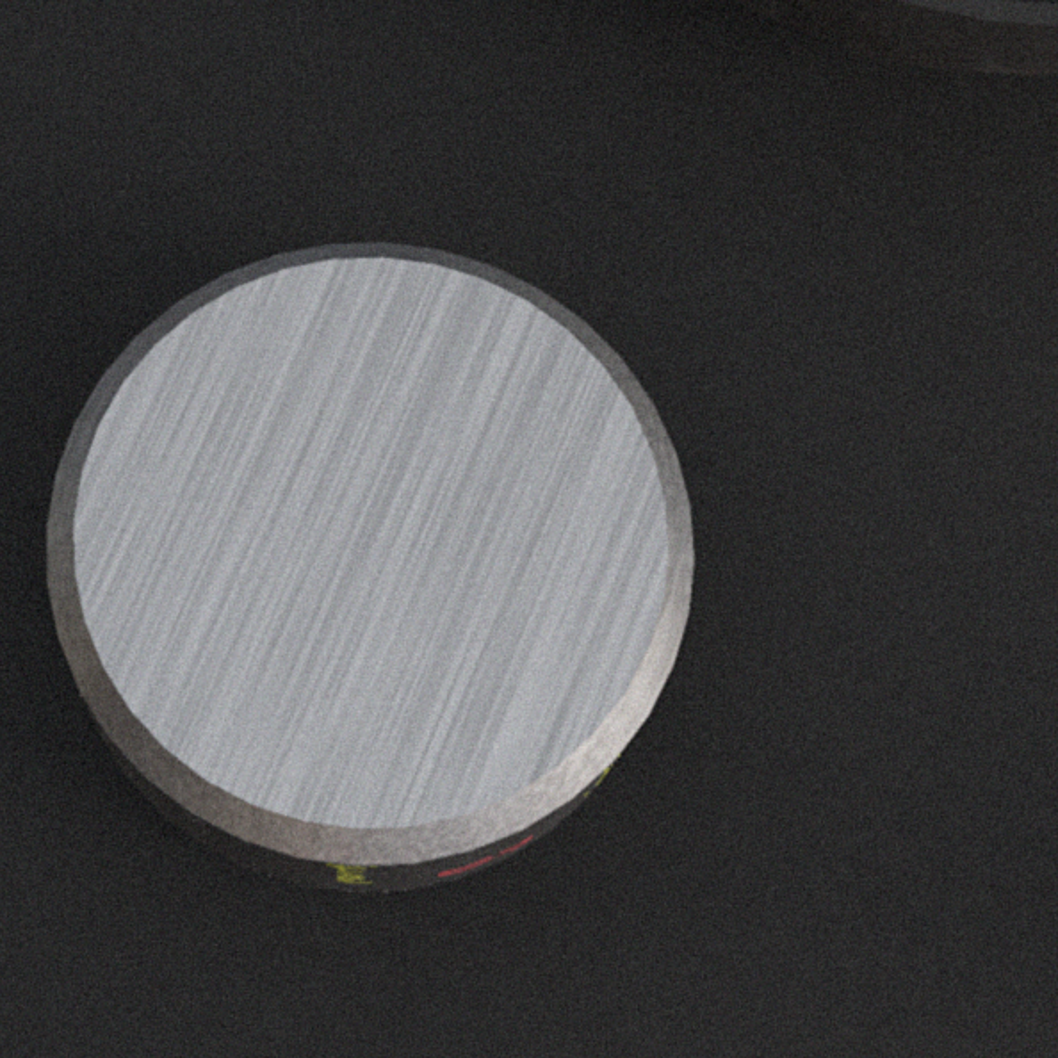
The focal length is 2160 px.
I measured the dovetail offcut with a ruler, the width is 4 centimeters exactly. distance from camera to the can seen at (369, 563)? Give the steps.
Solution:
Actual size ≈ 8.4 cm
Edge pixels: (111, 368), (619, 755)
Size in pixels = sqrt((619 - 111)^2 + (755 - 368)^2) = 639 px
Depth = focal length * actual size / size in pixels = 2160 * 8.4 / 639 = 28.4 cm
